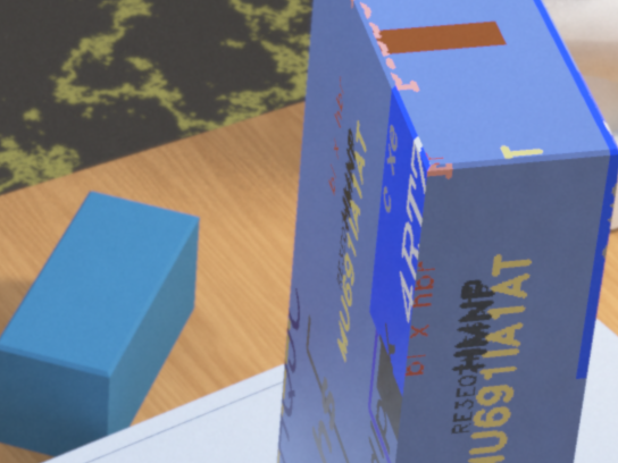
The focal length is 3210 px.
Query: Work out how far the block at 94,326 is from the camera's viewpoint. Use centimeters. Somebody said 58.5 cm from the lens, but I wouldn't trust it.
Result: 117
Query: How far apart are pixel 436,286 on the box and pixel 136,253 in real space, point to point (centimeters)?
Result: 59.2
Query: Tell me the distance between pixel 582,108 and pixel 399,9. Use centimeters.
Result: 4.6
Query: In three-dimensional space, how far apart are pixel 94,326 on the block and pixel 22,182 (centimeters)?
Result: 138
